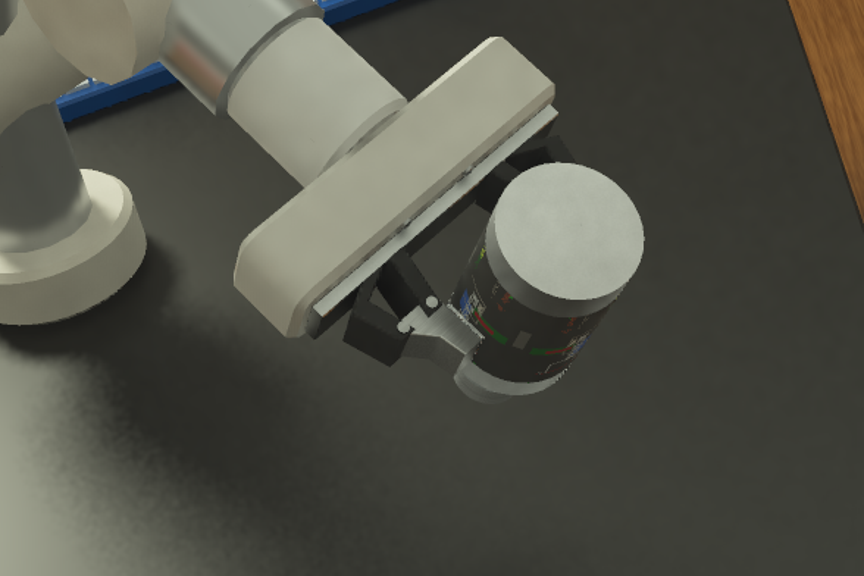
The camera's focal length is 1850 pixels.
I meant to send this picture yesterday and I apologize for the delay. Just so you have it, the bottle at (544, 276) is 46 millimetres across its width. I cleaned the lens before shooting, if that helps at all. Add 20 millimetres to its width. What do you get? 66 millimetres
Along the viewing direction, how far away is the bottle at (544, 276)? approximately 564 millimetres
